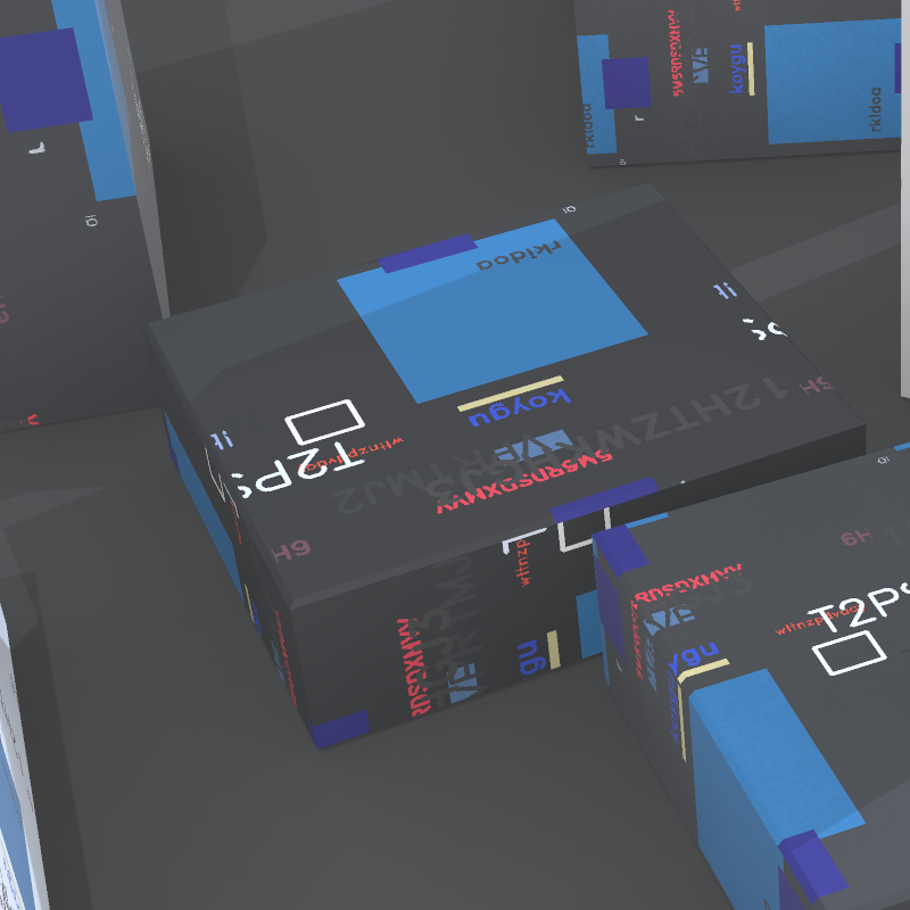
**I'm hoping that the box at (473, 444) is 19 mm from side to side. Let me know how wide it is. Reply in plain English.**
The width of the box at (473, 444) is 88 mm.

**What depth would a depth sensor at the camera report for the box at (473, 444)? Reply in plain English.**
Measured from the camera, the box at (473, 444) is 346 mm away.

